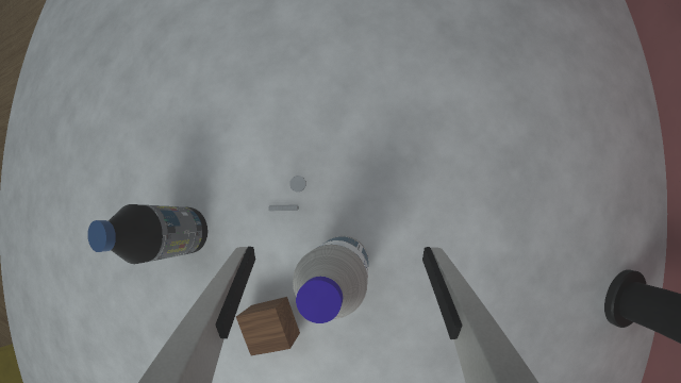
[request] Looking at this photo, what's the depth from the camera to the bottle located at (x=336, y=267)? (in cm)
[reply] Approximately 22.8cm.
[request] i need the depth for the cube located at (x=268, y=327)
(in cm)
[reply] Approximately 32.7cm.
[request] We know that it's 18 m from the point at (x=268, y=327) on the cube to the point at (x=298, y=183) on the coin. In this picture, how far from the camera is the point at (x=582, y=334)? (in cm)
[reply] Approximately 33.3cm.
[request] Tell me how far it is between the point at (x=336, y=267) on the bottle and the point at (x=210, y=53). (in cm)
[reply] Approximately 38cm.
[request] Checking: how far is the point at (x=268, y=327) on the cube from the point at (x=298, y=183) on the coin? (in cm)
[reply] Roughly 17.7cm. The 18 m figure must have the wrong number or unit.
